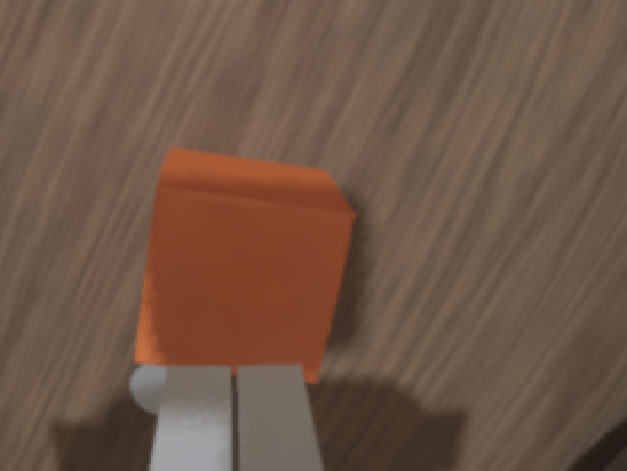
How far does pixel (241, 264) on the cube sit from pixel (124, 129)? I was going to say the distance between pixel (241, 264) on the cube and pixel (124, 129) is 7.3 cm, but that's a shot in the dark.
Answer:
5.3 cm.
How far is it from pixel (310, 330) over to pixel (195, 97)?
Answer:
6.4 cm.
